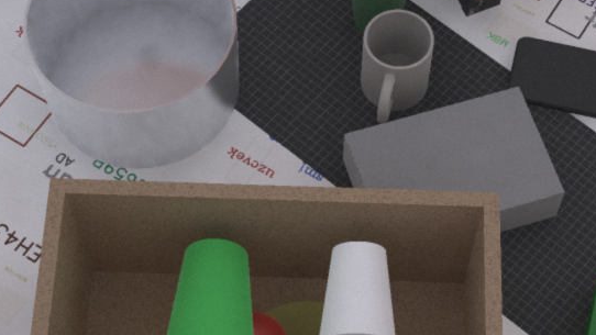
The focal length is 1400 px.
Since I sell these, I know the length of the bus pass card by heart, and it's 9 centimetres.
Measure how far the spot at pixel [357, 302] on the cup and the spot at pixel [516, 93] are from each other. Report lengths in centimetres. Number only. 32.4
